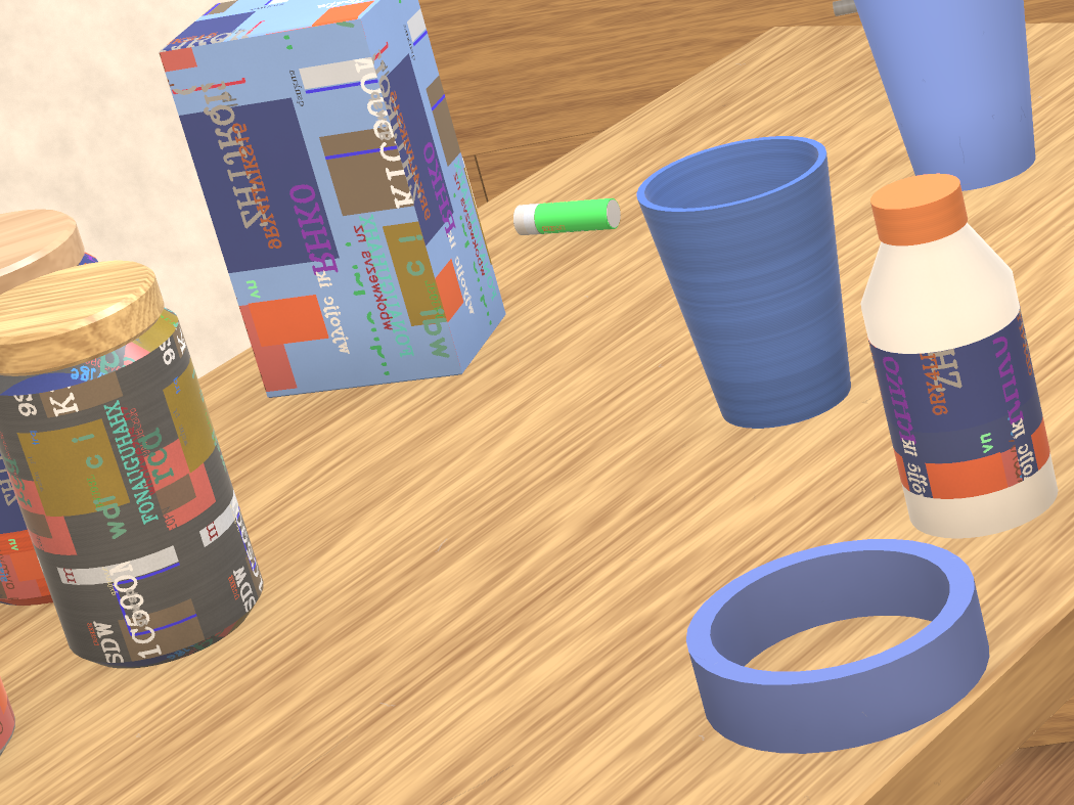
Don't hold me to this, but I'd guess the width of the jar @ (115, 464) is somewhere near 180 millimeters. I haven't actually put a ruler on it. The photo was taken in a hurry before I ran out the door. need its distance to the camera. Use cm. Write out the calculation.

Physical size ≈ 7.3 cm
Endpoints: (16, 498), (214, 432)
Size in the image = sqrt((214 - 16)^2 + (498 - 432)^2) = 209 px
Focal length ≈ 3000 px
Distance from the camera = focal length * physical size / size in the image = 3000 * 7.3 / 209 = 104.8 cm
